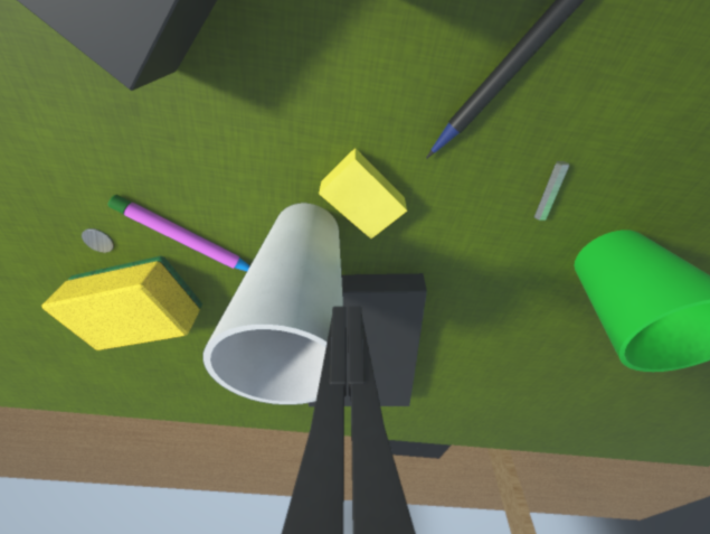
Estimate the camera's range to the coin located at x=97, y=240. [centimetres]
~24.3 centimeters
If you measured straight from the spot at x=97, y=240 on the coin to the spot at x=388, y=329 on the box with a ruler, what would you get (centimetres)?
~23.6 centimeters
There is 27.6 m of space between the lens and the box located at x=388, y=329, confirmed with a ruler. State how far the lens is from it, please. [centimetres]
27.6 m can't be right. It looks like about 27.6 centimeters.
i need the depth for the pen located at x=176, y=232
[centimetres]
~23 centimeters
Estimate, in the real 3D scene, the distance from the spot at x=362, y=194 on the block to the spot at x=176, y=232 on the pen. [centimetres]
~13.7 centimeters
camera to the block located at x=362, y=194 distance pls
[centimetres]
~19.9 centimeters
